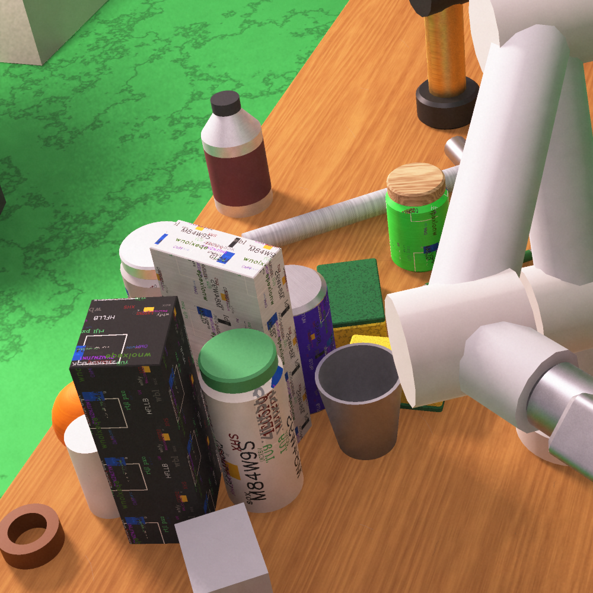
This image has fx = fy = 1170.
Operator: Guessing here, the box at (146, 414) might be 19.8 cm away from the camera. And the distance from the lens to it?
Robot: Relative to the camera, the box at (146, 414) sits at a depth of 83.5 cm.
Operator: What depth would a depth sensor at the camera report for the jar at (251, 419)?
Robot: The camera depth at the jar at (251, 419) is 86.8 cm.
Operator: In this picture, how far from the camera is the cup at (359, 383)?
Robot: The camera sees the cup at (359, 383) at a depth of 98.7 cm.
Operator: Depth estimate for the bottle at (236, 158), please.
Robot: In camera coordinates, the bottle at (236, 158) has a depth of 121 cm.
